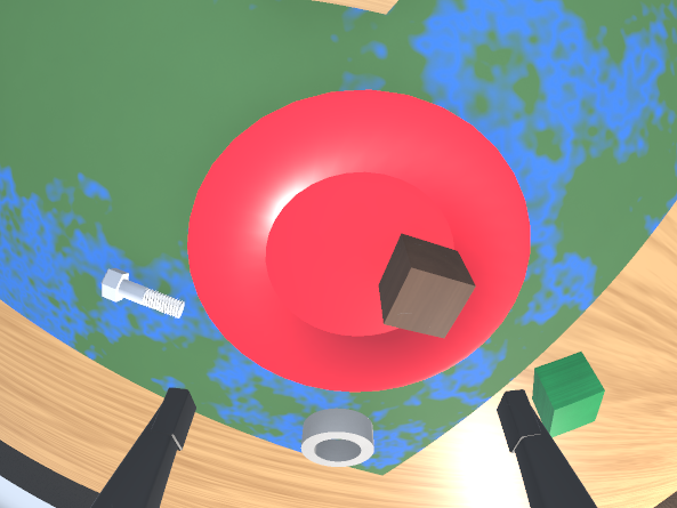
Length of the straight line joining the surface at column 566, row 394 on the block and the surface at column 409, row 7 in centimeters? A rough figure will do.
about 22 cm
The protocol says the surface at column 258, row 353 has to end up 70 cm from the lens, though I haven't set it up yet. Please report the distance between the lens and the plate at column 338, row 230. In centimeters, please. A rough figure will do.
about 16 cm
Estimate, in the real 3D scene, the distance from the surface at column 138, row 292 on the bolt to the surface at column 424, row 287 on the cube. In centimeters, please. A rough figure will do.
about 14 cm
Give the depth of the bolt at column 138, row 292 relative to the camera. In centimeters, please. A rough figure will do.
about 17 cm
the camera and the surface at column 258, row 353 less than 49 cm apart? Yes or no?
yes
